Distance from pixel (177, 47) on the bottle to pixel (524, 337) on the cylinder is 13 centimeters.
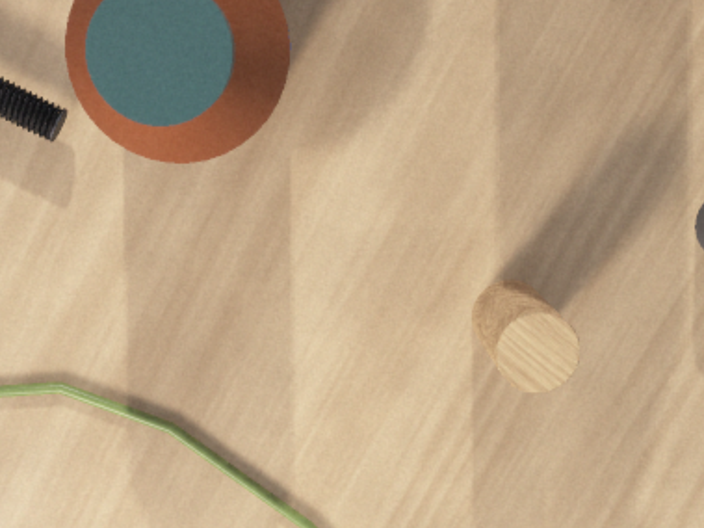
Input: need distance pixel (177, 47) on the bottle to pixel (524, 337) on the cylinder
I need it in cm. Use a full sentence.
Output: The Euclidean distance from pixel (177, 47) on the bottle to pixel (524, 337) on the cylinder measures 13 centimetres.
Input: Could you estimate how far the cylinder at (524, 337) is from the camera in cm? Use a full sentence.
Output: Measured from the camera, the cylinder at (524, 337) is 28 centimetres away.
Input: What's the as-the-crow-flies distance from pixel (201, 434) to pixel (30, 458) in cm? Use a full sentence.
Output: The distance from pixel (201, 434) to pixel (30, 458) is 5.2 centimetres.
